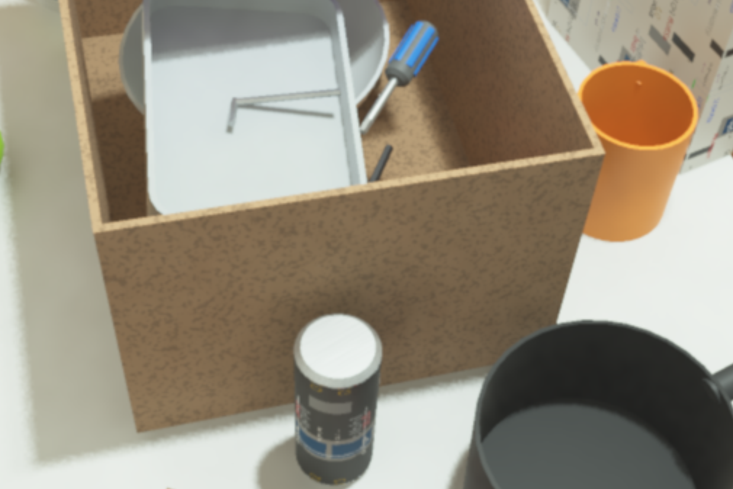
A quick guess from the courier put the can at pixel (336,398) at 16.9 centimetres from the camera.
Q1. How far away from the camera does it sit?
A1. ~74.6 centimetres.

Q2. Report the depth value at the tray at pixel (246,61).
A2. ~87.8 centimetres.

